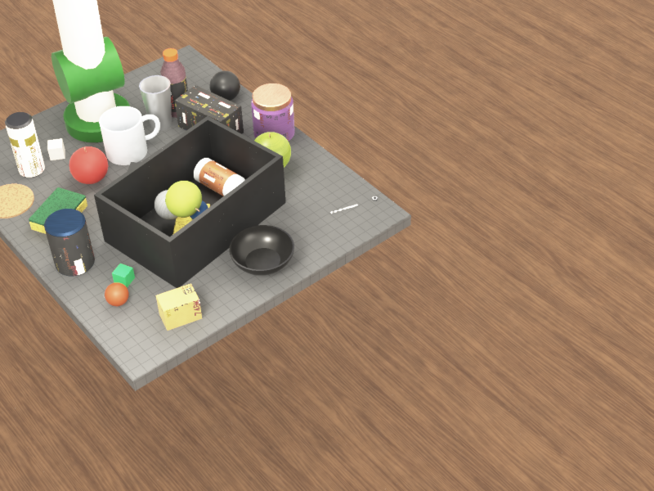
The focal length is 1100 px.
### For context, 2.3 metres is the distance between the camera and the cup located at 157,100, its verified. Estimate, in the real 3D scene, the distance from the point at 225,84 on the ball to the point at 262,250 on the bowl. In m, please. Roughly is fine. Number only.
0.5

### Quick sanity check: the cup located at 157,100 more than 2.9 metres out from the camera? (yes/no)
No.

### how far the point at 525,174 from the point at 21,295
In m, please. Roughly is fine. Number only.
1.6

